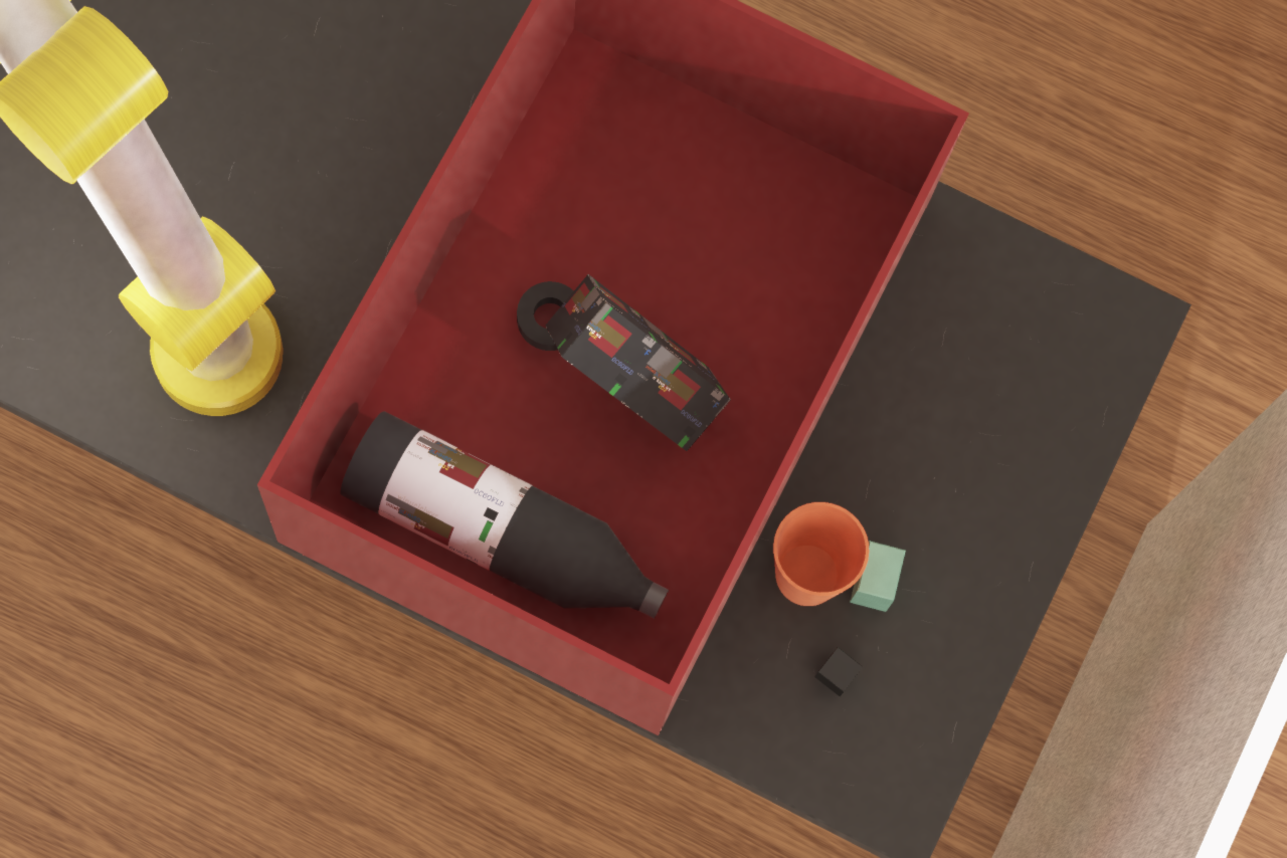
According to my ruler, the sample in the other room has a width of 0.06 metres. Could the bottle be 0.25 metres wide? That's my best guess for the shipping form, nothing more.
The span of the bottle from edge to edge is 0.09 metres.
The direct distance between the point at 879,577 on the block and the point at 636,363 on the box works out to 0.3 metres.
